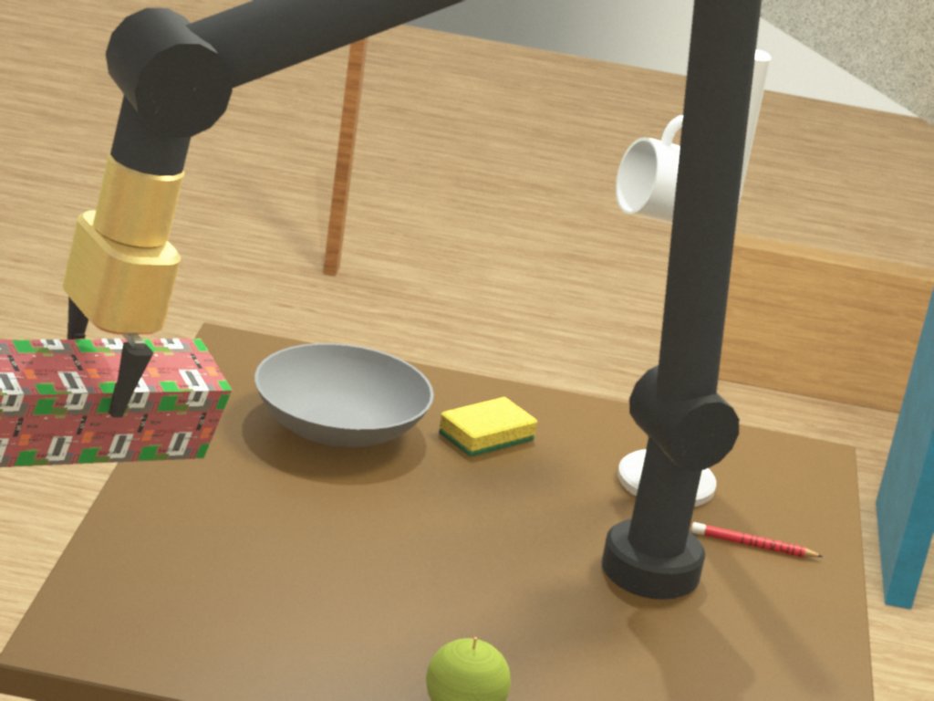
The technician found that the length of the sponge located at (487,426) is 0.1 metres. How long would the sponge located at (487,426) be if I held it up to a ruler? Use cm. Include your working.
Actual size = 10.0 cm (given)
So the length is 10.0 cm.
